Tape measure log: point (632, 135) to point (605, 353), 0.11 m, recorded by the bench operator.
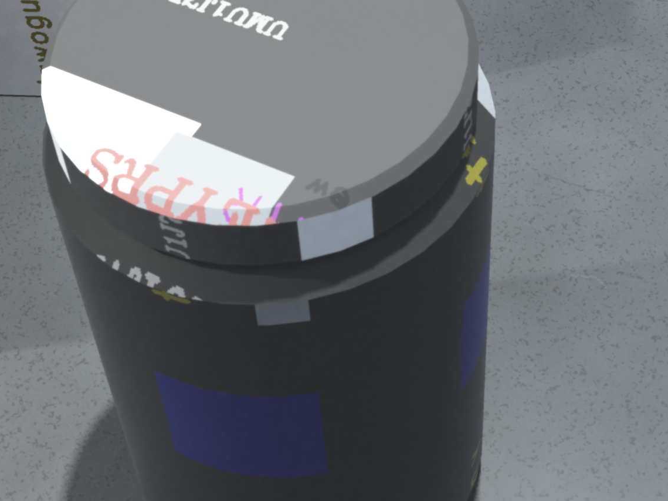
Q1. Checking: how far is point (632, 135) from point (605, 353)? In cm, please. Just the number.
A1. 11

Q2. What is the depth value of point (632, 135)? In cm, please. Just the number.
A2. 61.7

